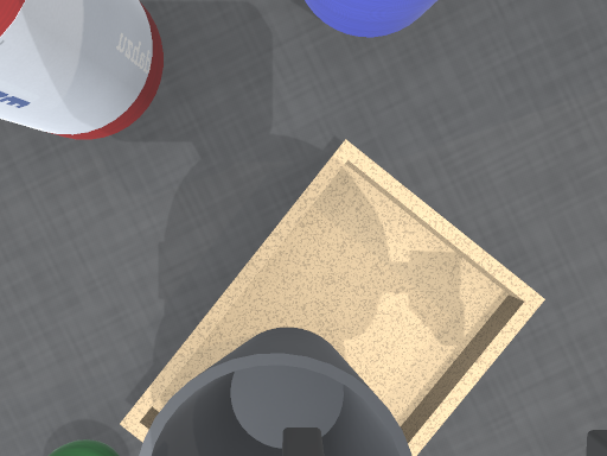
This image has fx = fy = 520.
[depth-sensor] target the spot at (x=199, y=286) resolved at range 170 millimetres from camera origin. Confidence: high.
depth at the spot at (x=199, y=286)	170 millimetres
